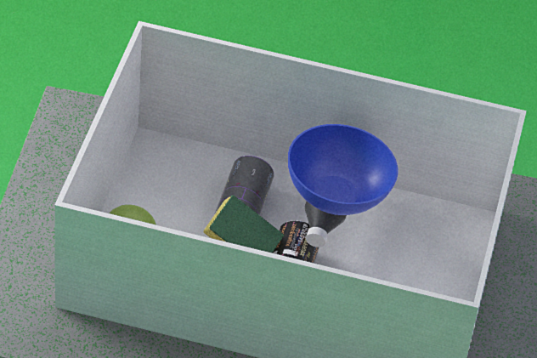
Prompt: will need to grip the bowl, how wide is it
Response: 0.16 m.

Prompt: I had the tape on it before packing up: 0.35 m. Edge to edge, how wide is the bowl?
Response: 0.35 m.

